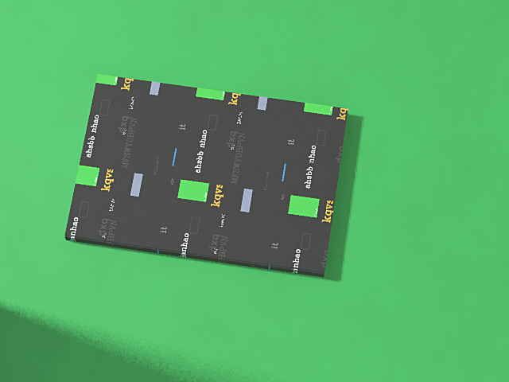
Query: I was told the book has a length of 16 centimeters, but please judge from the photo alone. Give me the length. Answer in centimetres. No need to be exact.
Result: around 20 centimeters
